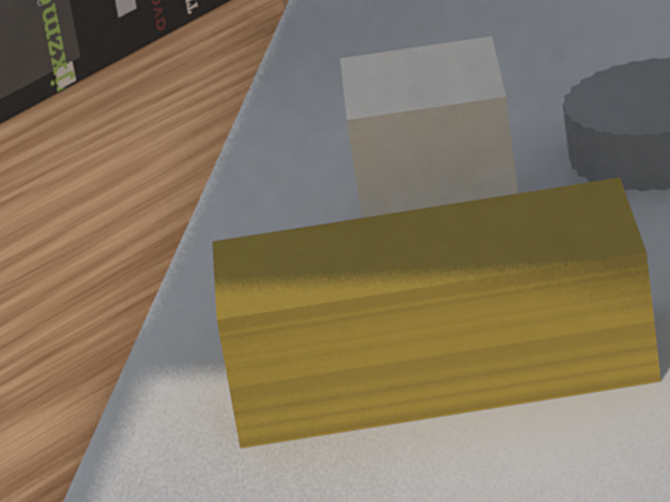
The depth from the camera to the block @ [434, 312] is 58.1 cm.
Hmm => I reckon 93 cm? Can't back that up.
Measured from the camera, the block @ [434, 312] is 58.1 cm away.
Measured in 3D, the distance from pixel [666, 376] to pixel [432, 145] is 8.3 cm.
